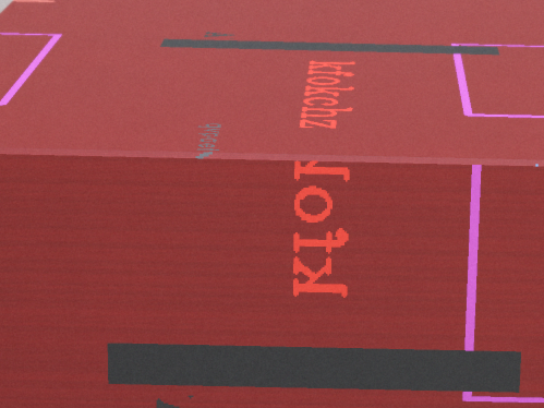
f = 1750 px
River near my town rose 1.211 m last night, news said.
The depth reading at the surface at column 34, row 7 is 0.375 m.
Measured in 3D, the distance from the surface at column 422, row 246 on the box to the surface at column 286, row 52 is 0.075 m.
